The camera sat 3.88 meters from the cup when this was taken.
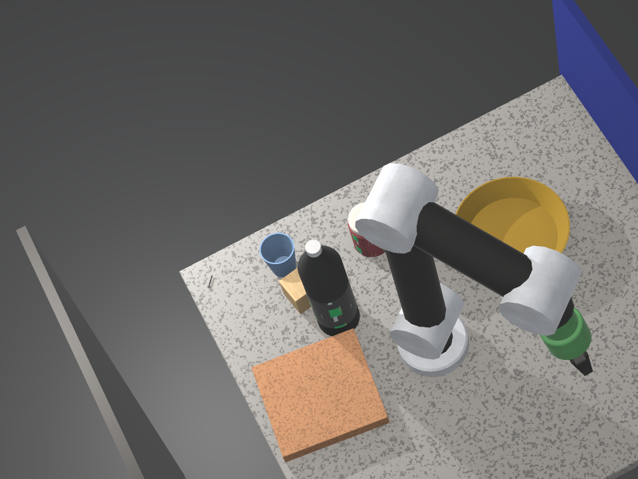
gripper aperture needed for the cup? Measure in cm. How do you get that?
Depth = 388.0 cm (as stated)
Opposite edges: (266, 263), (293, 243)
Apparent span = √((293 − 266)² + (263 − 243)²) = 34 px
Focal length ≈ 1870 px
Physical span = depth × apparent span / focal length = 388.0 × 34 / 1870 = 7.1 cm
